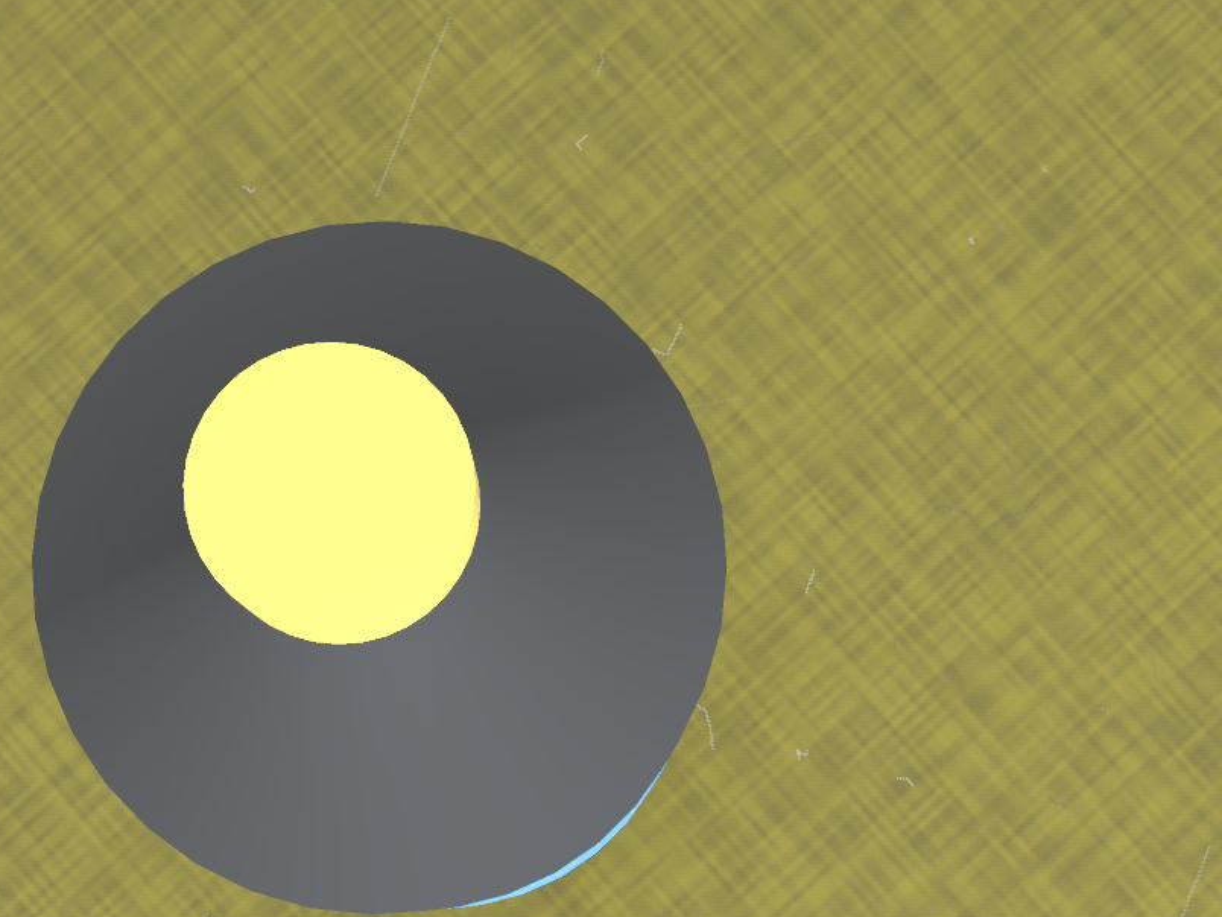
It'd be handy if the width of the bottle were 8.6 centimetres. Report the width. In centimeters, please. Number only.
8.7
